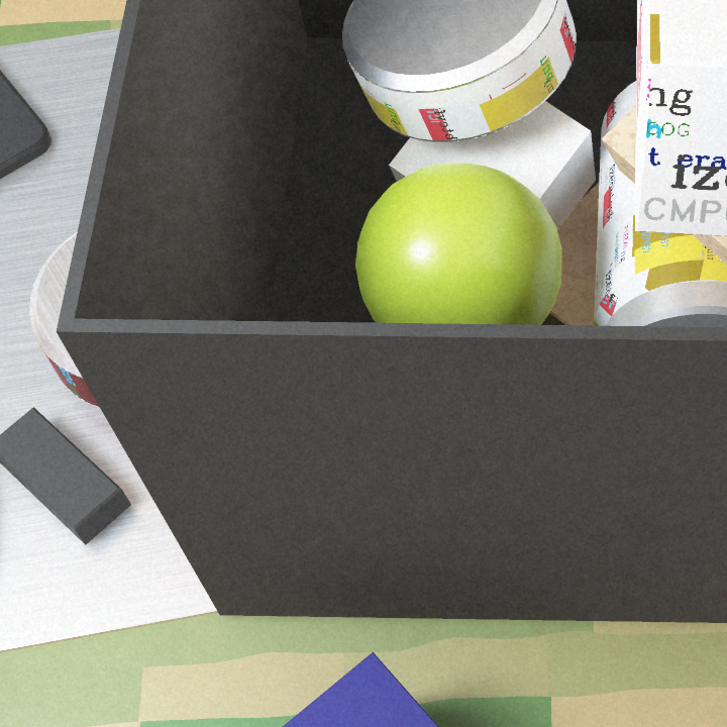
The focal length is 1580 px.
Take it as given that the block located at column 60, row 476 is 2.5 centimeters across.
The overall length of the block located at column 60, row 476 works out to 5.8 centimeters.
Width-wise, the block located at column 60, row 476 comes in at 2.5 centimeters.
